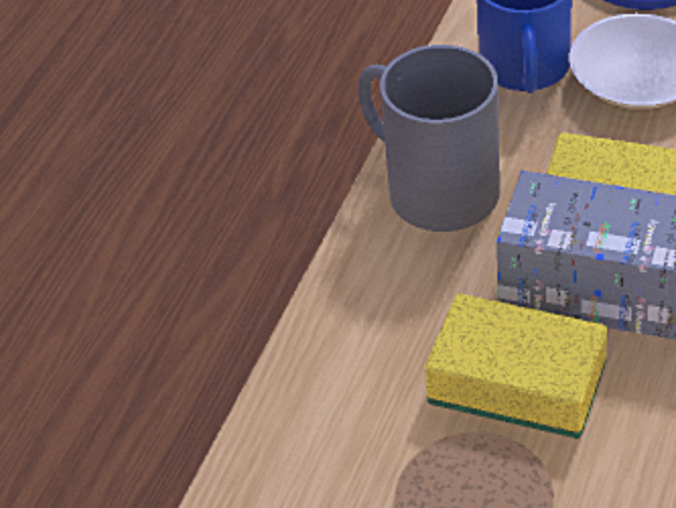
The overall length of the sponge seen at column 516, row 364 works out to 11cm.
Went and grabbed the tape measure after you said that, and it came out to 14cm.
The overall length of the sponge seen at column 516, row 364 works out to 14cm.
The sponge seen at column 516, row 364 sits 142.5cm from the camera.
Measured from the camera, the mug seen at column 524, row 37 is 167.2cm away.
